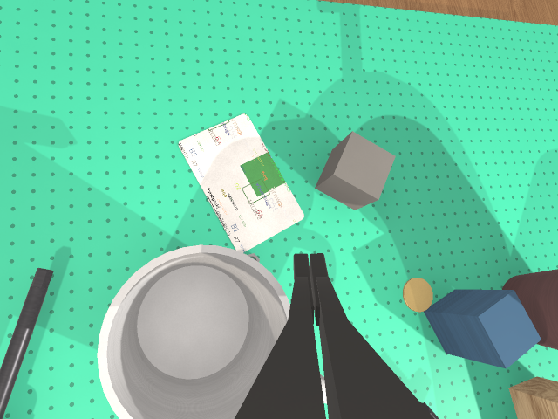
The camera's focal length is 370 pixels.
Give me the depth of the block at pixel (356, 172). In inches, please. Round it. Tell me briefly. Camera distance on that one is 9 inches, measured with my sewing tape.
From what you told me, 9 inches.
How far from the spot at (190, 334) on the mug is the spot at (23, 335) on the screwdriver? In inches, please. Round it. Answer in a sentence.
I get 3 inches.
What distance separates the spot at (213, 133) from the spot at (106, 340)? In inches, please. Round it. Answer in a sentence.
It comes to 6 inches.
